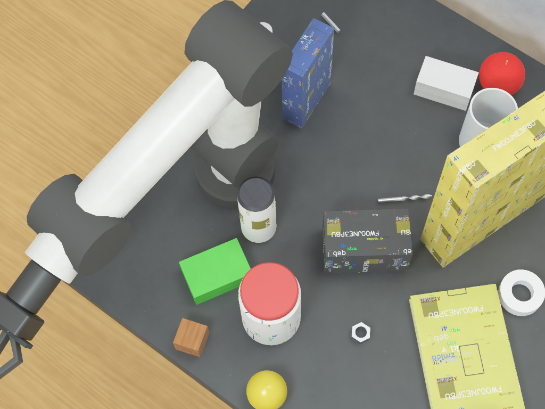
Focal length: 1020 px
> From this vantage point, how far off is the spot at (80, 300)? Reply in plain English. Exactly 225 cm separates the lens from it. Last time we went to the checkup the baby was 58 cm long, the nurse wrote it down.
The camera is 225 cm from the spot at (80, 300).
